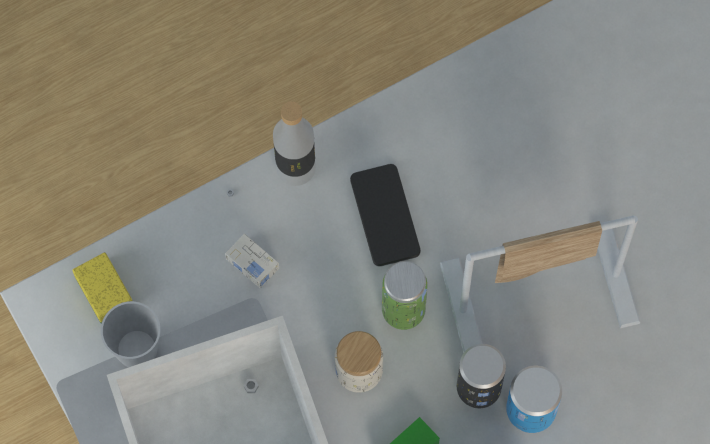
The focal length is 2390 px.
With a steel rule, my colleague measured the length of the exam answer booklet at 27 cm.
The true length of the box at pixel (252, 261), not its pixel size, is 7 cm.
